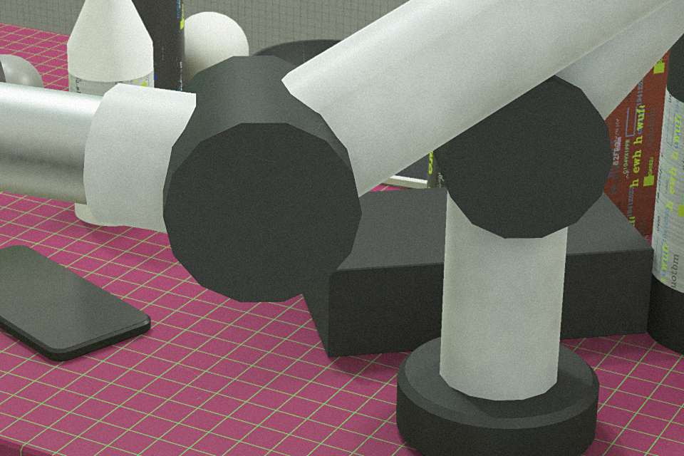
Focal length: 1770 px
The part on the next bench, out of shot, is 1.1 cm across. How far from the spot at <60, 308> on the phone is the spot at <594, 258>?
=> About 33 cm
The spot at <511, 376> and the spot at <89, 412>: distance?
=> About 24 cm
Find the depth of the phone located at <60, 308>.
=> About 109 cm
